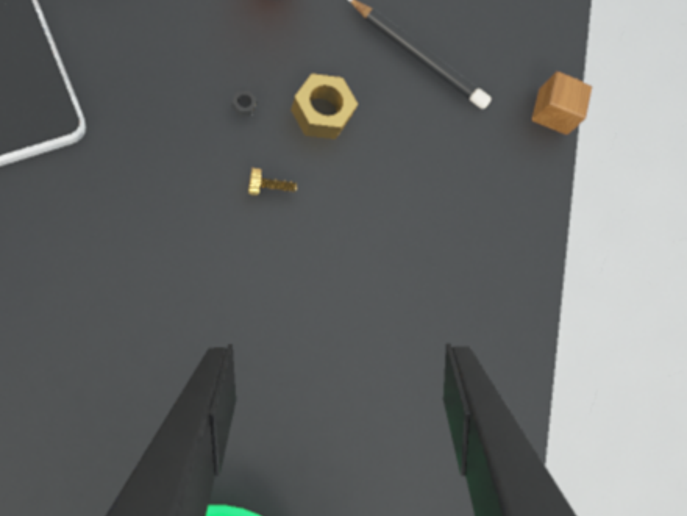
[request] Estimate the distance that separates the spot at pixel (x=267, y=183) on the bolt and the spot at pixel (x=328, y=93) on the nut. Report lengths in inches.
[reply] 2.8
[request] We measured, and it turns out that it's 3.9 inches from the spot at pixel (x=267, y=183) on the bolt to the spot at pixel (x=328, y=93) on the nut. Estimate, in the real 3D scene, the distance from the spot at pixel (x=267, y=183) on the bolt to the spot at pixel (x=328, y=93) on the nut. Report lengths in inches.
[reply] 3.9
